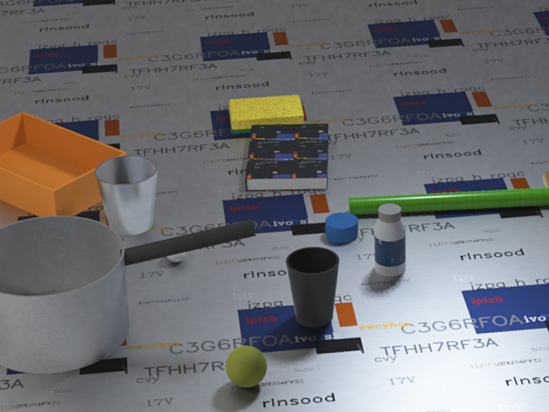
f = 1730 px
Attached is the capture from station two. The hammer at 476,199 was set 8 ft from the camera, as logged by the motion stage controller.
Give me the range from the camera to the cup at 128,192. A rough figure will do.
8 ft.
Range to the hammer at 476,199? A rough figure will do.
8 ft.
